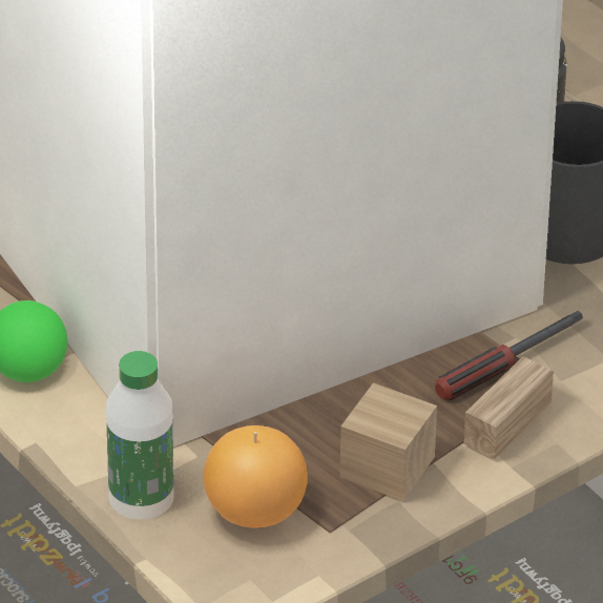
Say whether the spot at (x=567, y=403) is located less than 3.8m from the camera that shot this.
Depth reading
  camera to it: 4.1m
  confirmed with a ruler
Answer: No
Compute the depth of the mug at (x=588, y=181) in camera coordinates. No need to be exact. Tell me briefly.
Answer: It's 4.2m away.
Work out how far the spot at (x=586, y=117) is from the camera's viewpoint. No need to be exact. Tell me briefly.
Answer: It's 4.3m away.
